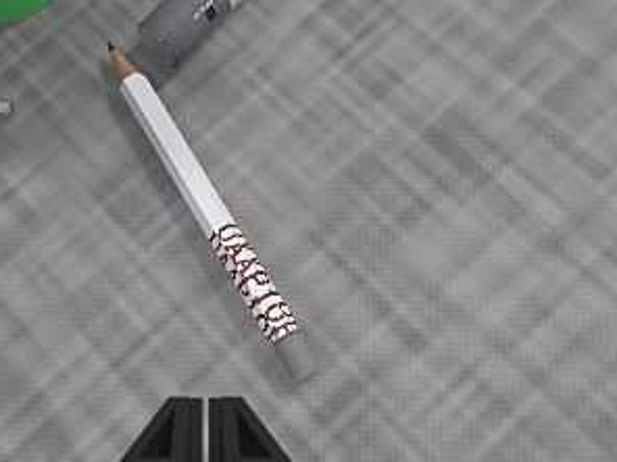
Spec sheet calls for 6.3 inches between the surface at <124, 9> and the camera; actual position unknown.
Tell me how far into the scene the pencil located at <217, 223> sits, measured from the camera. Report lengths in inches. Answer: About 7.5 inches
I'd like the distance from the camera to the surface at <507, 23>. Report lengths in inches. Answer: About 8.6 inches
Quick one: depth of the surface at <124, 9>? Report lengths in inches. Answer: About 8.7 inches
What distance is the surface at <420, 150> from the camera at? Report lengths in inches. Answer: About 8.1 inches
